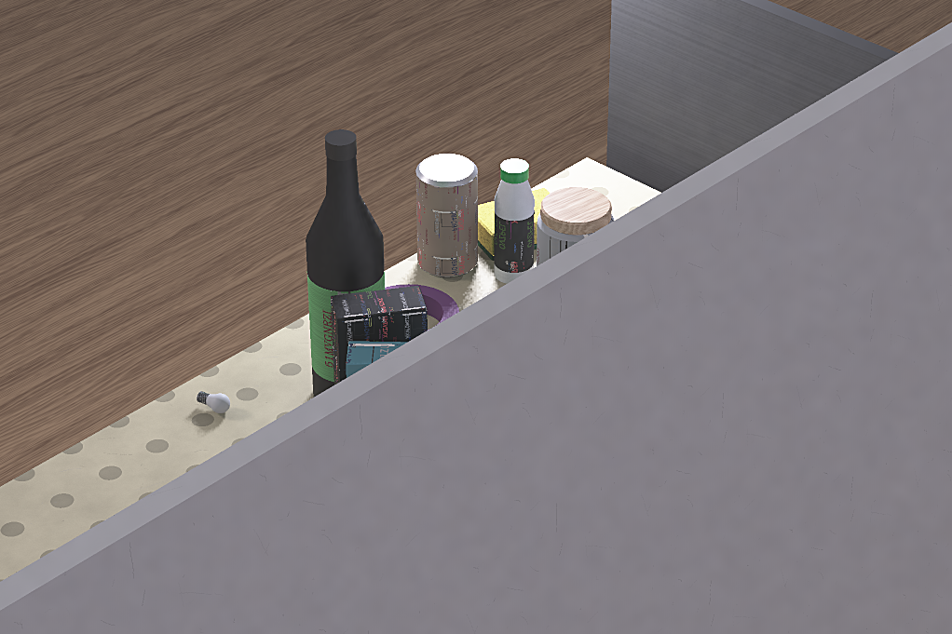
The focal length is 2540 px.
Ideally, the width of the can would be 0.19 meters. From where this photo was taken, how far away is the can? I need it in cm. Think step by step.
True span ~ 6.5 cm
Endpoints: (416, 215), (477, 215)
Apparent span = 477 - 416 = 61 px
Distance from the camera = focal length * true span / apparent span = 2540 * 6.5 / 61 = 270.7 cm
